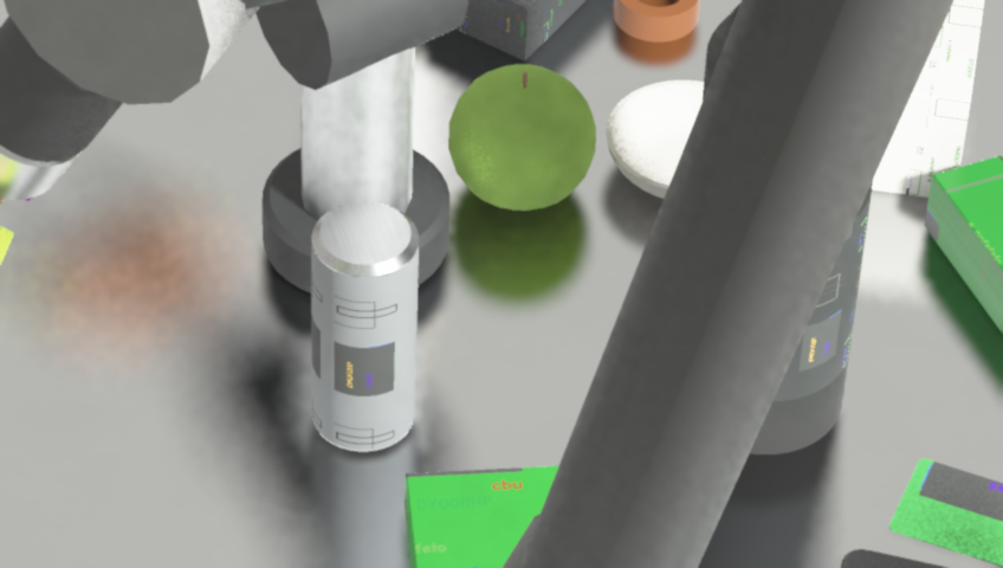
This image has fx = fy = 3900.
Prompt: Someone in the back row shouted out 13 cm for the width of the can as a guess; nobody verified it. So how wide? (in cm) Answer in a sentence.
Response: The can measures 5 cm across.

